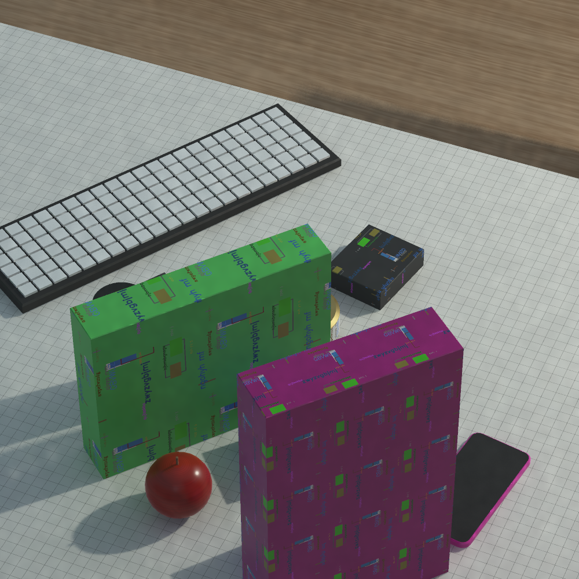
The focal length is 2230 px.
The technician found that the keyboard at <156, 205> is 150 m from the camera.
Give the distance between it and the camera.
That 150 m doesn't fit this picture. I'd estimate 2.57 m.
